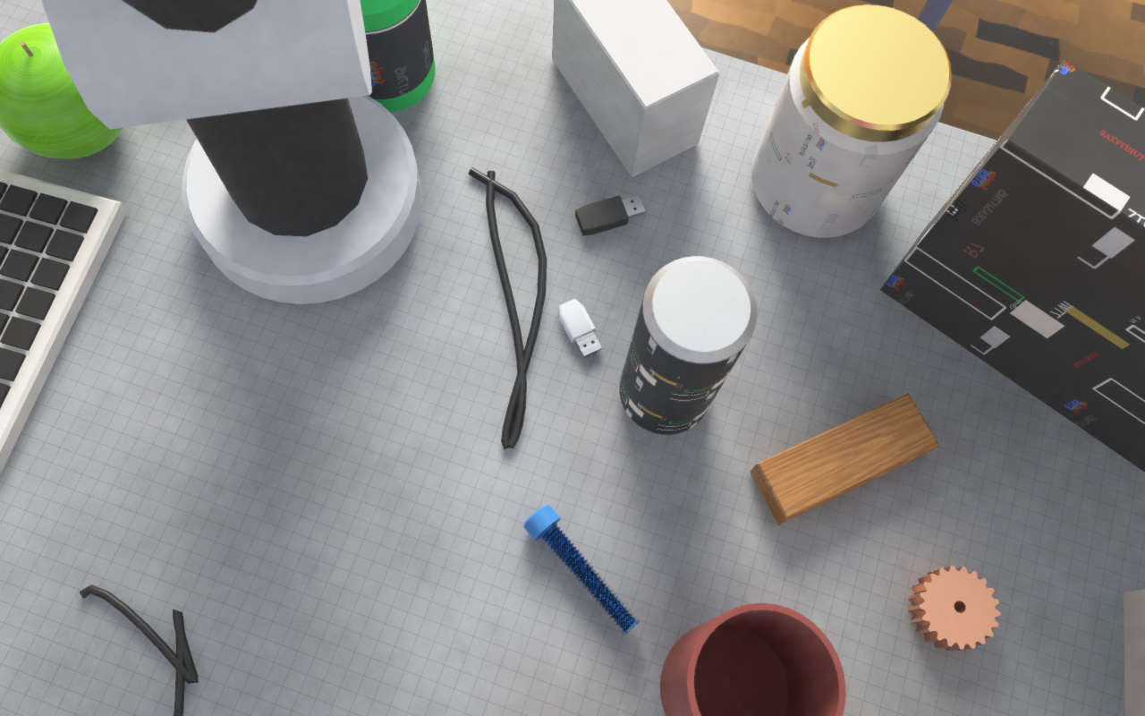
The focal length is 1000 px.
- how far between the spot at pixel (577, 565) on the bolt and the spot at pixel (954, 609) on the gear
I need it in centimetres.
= 20.1
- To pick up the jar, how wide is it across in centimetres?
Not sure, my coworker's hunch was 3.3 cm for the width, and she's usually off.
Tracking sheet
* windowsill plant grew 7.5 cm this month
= 8
